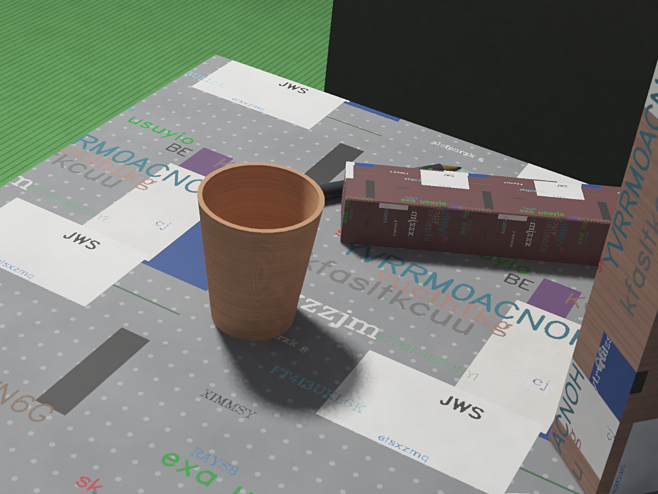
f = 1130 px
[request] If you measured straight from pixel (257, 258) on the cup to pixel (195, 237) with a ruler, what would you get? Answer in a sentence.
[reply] Measured in 3D, the distance from pixel (257, 258) on the cup to pixel (195, 237) is 14 cm.
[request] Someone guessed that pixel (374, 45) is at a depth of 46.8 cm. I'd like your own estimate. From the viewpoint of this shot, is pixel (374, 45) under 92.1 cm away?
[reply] nope
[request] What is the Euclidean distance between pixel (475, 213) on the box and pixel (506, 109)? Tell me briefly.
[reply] Straight-line distance, pixel (475, 213) on the box to pixel (506, 109): 42.4 cm.
